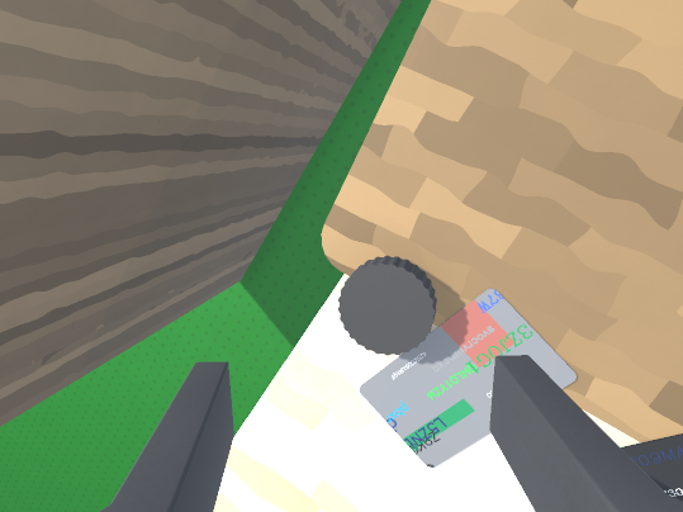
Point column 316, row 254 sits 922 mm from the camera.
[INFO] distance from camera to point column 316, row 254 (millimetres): 922
